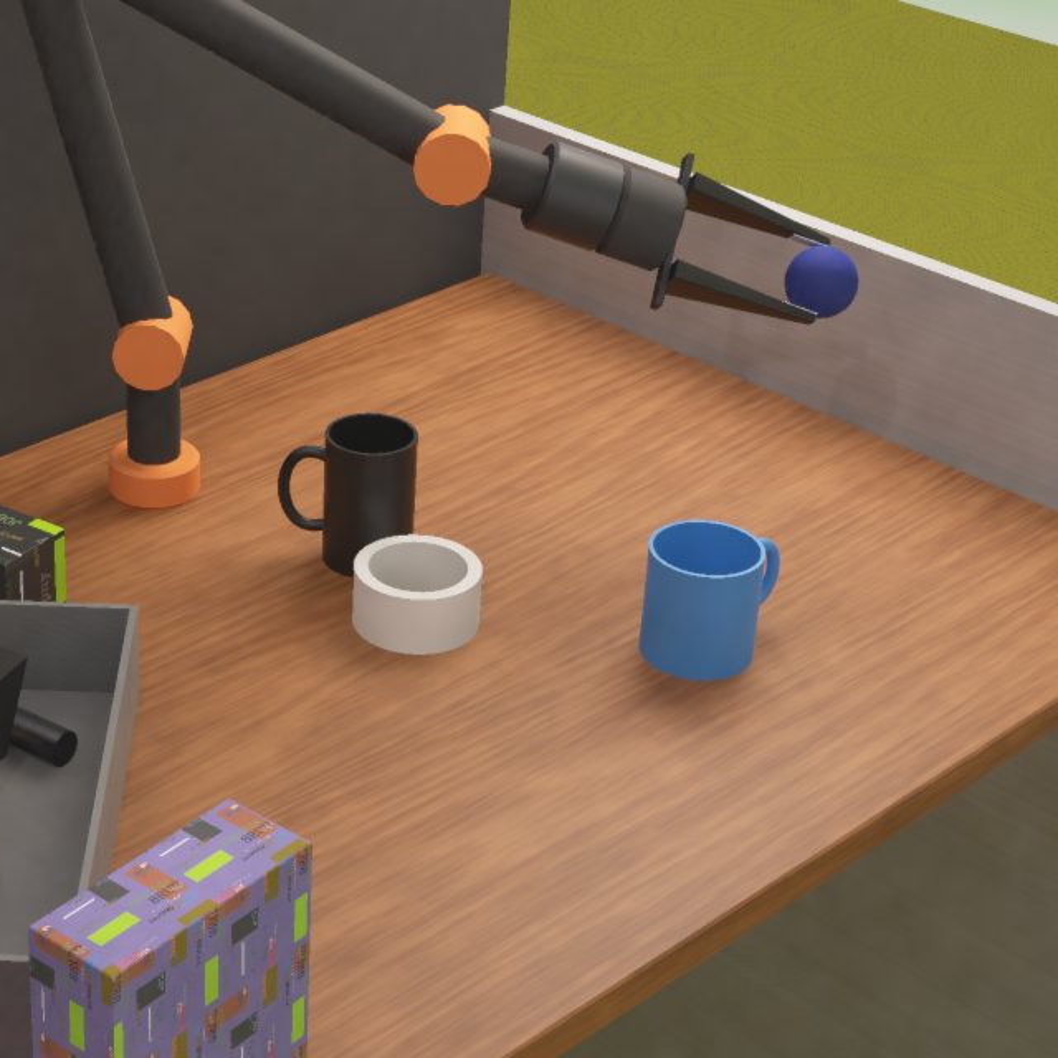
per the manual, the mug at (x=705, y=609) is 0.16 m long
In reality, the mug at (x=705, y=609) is 0.11 m wide.
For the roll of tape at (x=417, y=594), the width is 0.12 m.
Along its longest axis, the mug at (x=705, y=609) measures 0.16 m.
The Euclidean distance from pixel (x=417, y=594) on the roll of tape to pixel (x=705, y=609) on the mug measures 0.27 m.
